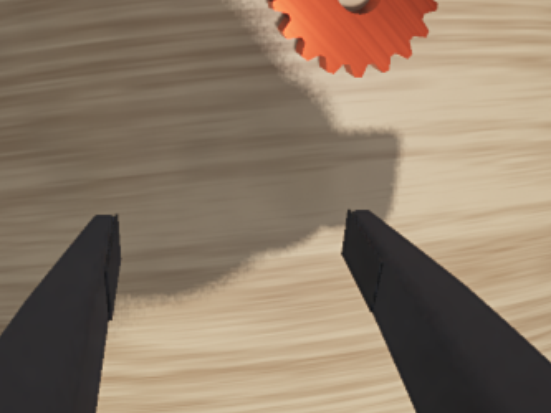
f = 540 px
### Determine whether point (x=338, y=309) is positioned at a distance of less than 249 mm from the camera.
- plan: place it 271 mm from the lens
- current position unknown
Yes.

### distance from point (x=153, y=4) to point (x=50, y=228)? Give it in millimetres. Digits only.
78

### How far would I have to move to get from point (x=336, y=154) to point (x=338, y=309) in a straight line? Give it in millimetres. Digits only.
61

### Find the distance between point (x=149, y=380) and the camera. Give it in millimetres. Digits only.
198

